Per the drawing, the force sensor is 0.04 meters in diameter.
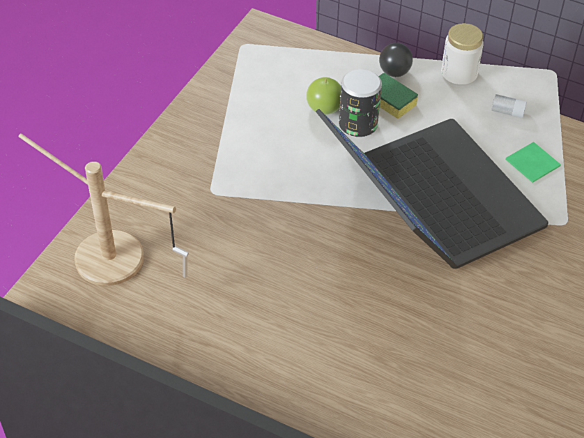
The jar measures 0.07 meters across.
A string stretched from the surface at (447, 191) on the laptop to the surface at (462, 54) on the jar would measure 0.3 meters.
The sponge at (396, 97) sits 2.09 meters from the camera.
